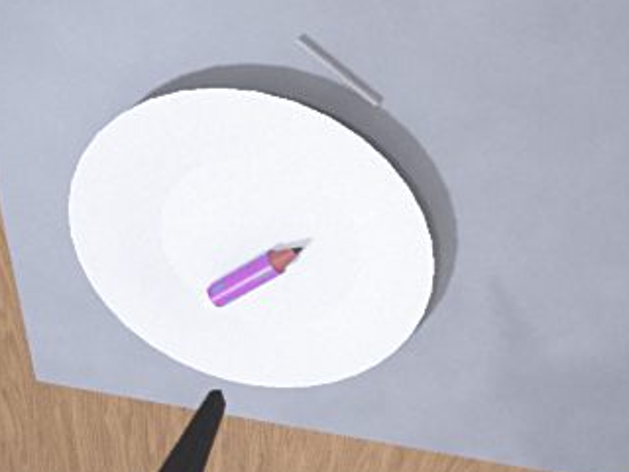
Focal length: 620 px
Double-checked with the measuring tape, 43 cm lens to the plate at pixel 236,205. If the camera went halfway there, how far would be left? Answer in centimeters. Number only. 21.5
